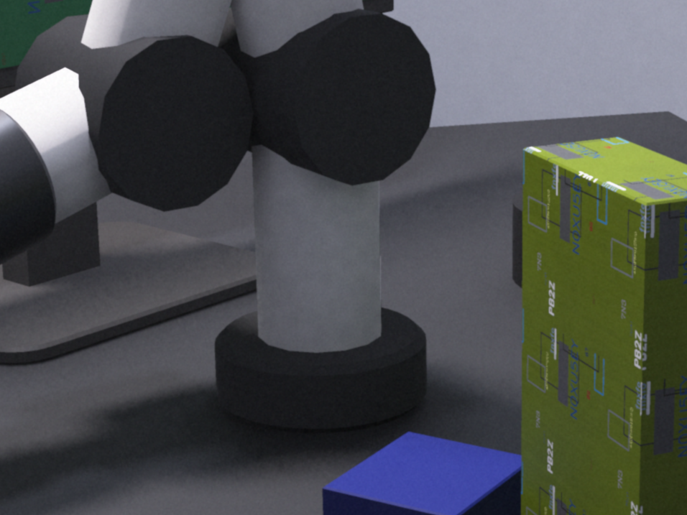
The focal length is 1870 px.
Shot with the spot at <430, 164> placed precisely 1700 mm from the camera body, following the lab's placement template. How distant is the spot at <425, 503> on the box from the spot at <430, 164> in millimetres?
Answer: Straight line: 841 millimeters.
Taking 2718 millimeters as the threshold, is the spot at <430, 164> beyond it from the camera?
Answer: no
